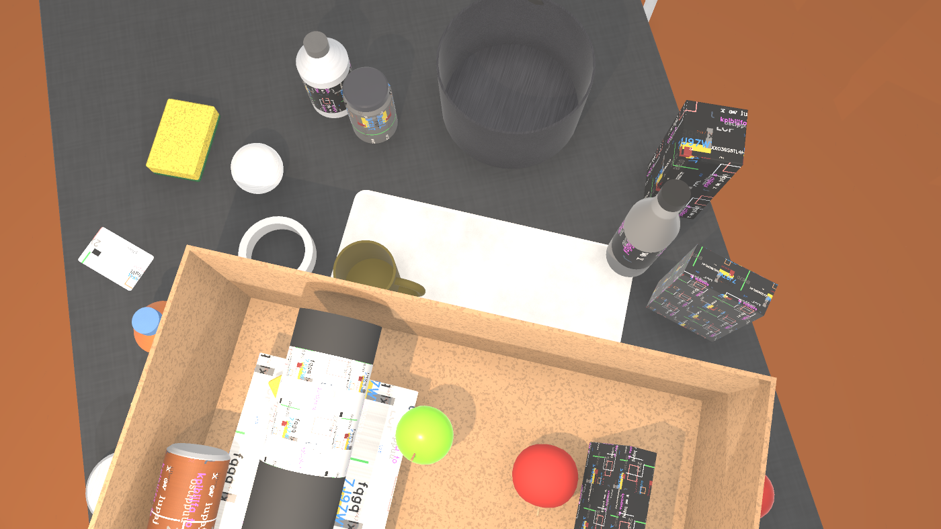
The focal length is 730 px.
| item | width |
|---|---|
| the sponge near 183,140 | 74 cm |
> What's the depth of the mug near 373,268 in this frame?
963 mm
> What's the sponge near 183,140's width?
I think there's been a mix-up: it looks like 74 mm, not 74 cm.
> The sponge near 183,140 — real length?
107 mm
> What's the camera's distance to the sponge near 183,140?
985 mm
